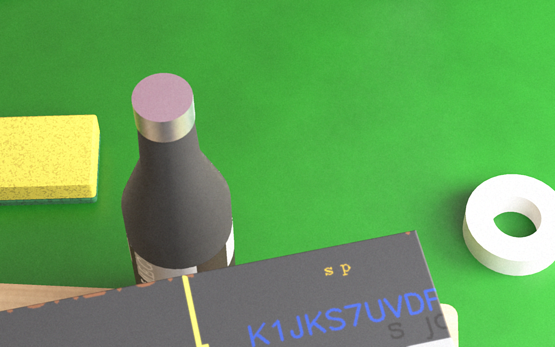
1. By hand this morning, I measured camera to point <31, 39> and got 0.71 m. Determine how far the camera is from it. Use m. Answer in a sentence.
That's 0.71 m.
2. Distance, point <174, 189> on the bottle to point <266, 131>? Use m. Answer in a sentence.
I get 0.182 m.
